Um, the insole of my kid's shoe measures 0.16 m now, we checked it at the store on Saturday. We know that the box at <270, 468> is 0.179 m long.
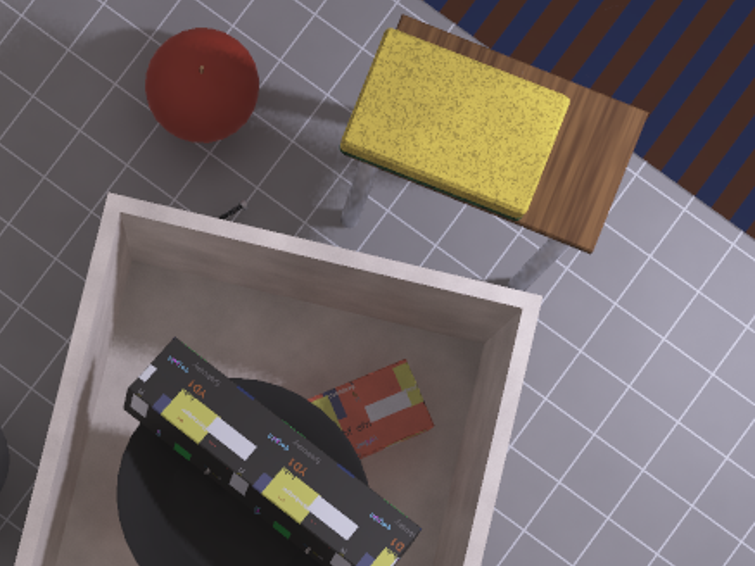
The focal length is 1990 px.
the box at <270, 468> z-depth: 1.116 m
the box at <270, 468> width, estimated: 0.05 m
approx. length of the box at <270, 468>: 0.179 m
